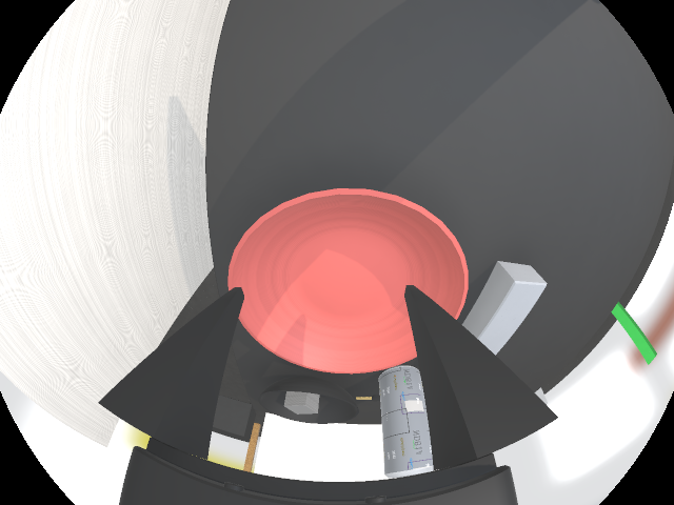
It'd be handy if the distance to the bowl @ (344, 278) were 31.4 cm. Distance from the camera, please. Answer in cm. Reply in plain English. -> About 17.2 centimeters from the camera.
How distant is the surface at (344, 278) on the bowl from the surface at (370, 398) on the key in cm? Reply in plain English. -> ~23.8 centimeters
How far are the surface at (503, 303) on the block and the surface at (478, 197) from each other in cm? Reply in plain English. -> That's roughly 8.9 centimeters.
